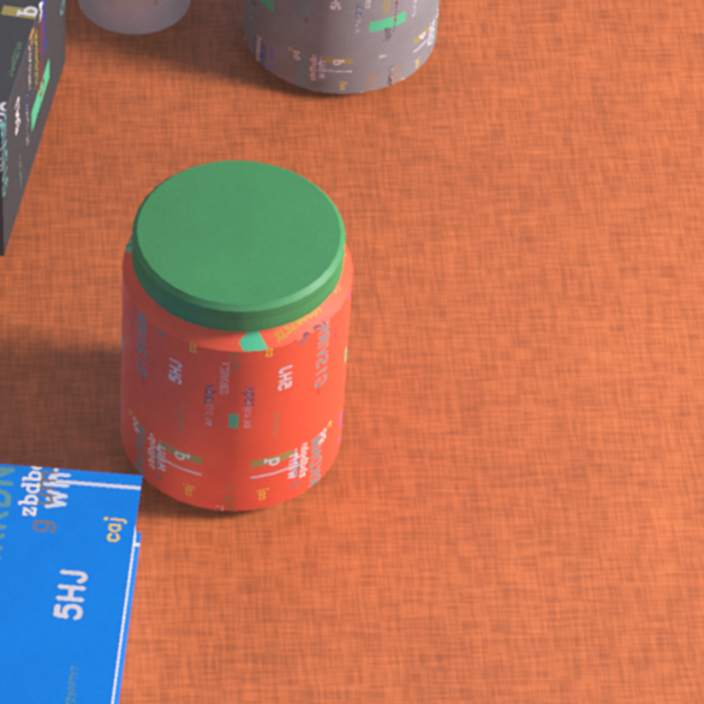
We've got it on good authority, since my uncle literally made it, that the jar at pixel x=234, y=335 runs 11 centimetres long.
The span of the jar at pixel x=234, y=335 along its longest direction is 11 centimetres.
